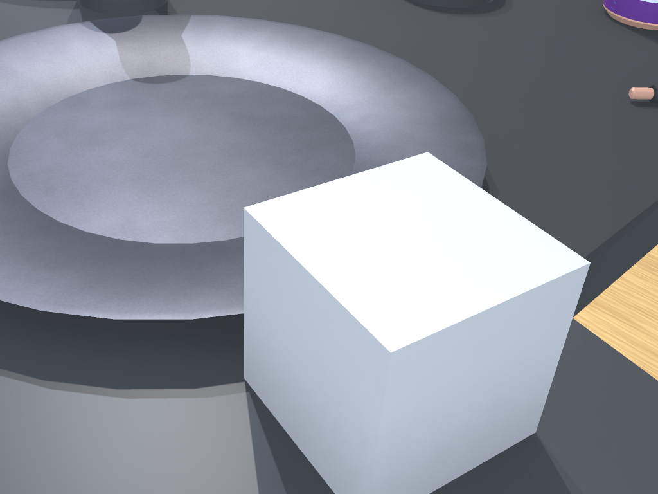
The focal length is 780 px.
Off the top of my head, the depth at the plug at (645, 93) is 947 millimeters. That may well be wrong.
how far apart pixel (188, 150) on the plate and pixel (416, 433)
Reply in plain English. Roughly 177 millimeters in a straight line.
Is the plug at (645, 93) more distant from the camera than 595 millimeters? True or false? false
